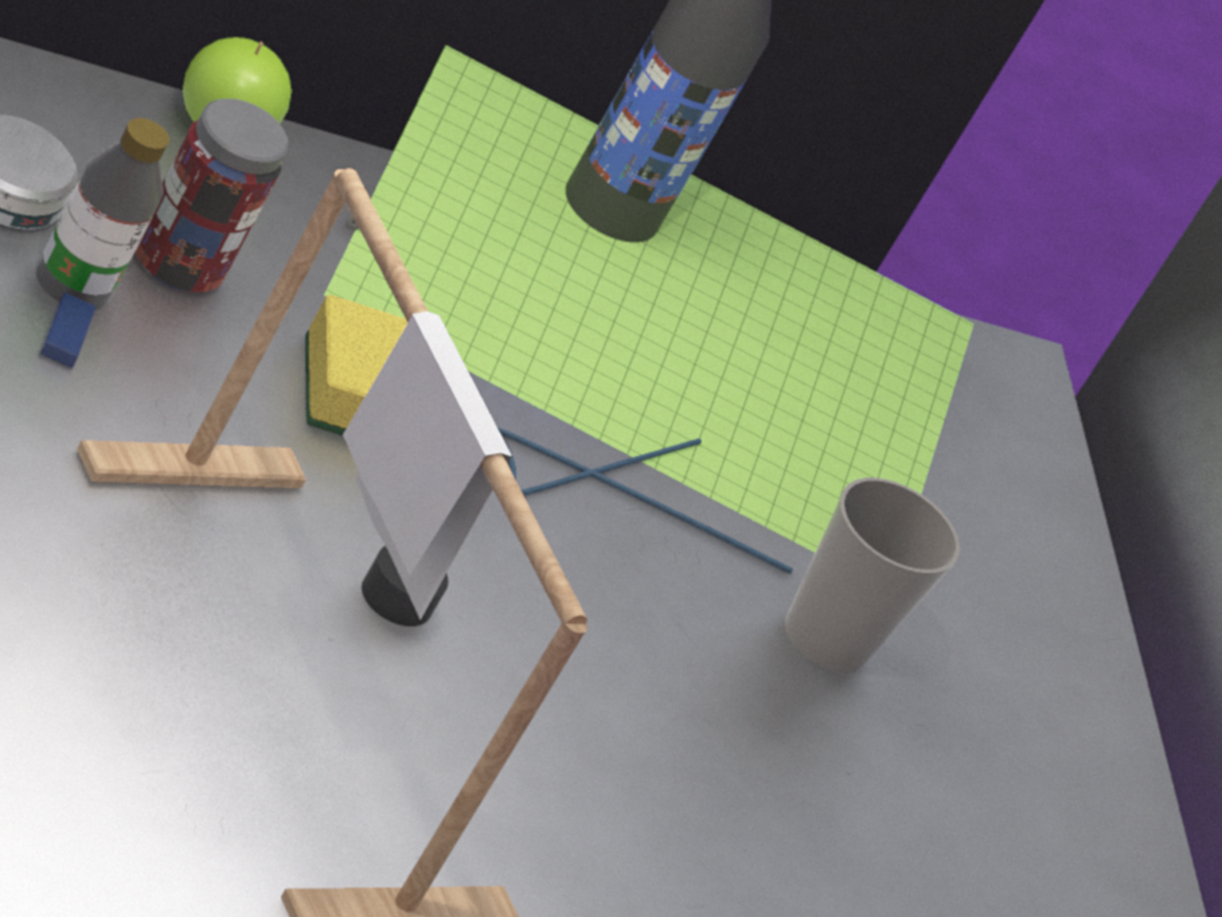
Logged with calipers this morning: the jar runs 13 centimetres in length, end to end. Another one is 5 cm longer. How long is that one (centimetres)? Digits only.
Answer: 18
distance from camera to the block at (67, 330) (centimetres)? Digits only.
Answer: 355
